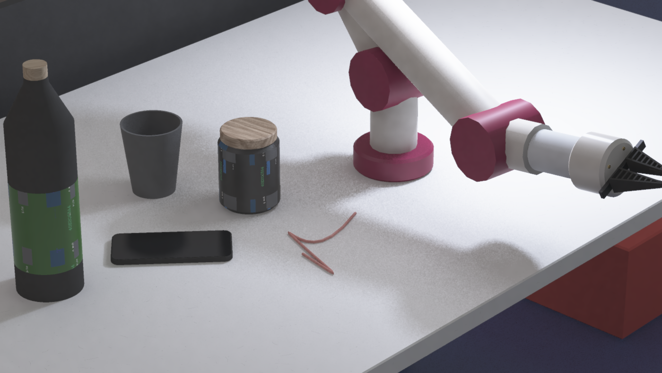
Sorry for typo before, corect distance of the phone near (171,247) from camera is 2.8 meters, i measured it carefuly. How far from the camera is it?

2.8 meters.

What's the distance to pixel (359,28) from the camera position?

About 2.96 meters.

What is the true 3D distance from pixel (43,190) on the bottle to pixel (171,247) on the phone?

About 0.25 meters.

